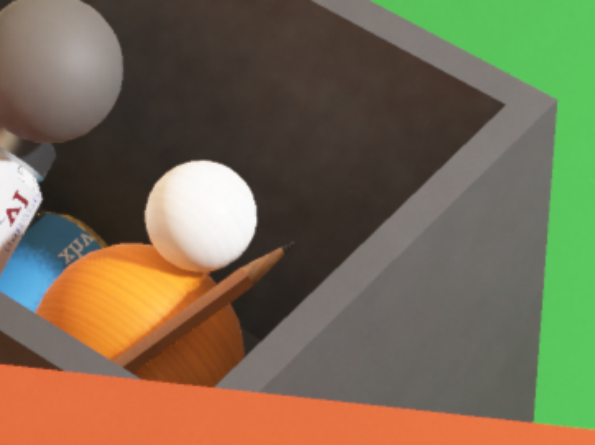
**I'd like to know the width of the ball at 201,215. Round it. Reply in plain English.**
My estimate is 4 cm.

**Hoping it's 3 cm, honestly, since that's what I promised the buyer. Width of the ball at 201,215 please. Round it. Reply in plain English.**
Approximately 4 cm.

